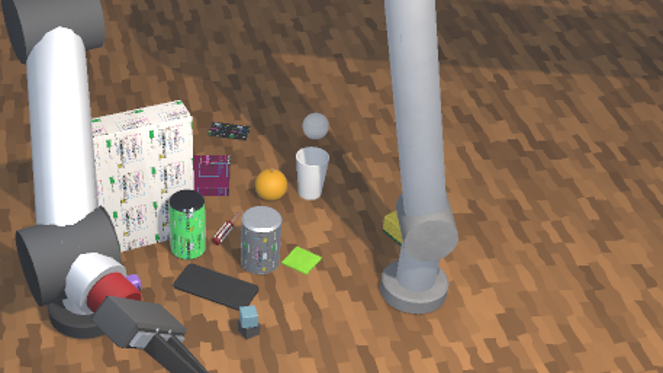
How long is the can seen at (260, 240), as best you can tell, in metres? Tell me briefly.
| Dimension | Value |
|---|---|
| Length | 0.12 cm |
It looks closer to 0.12 metres, so I'd double-check that 0.12 cm.

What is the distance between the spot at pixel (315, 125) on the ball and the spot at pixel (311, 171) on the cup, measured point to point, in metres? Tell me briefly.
It comes to 0.21 metres.

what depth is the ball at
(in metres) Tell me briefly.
The ball sits about 2.16 metres away.

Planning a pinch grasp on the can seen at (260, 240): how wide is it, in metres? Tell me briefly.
I'd put it at 0.07 metres.

